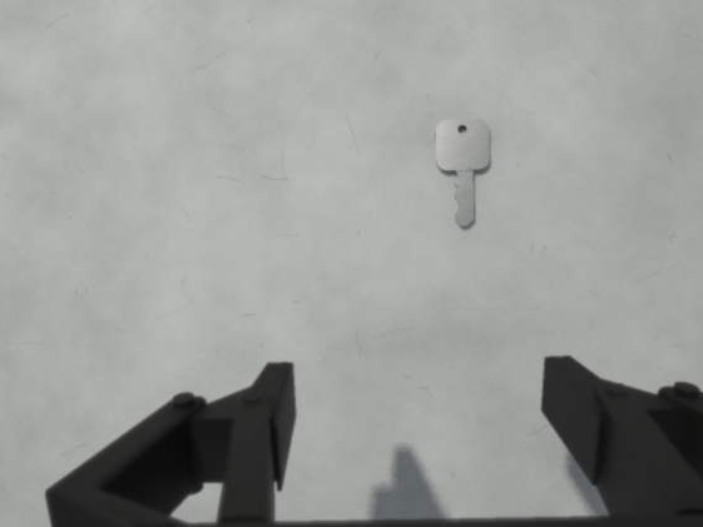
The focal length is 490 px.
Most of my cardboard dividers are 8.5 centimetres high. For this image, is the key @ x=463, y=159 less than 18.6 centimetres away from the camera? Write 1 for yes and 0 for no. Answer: 0
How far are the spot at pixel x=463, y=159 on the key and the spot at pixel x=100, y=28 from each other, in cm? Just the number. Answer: 19.7
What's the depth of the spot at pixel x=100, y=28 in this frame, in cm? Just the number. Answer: 25
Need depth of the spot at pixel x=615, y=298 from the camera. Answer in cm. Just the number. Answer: 21.2
